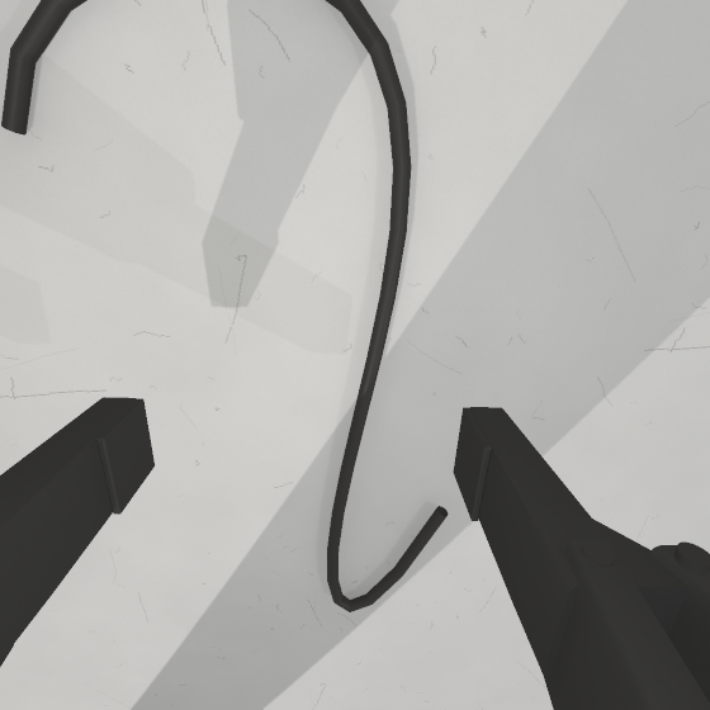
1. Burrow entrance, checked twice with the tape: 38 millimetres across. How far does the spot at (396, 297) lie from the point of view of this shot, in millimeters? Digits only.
134
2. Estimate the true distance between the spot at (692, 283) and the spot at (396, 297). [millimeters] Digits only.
97
